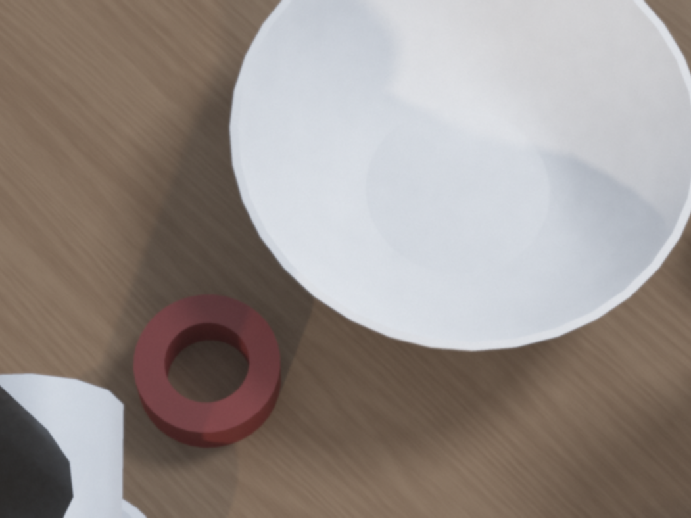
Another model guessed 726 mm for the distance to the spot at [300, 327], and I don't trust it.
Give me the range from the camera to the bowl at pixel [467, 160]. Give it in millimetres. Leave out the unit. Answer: 800
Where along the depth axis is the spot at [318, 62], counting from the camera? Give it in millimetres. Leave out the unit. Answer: 789
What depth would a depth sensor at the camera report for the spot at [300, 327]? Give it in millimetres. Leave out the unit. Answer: 776
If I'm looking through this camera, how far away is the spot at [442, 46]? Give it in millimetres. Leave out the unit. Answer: 808
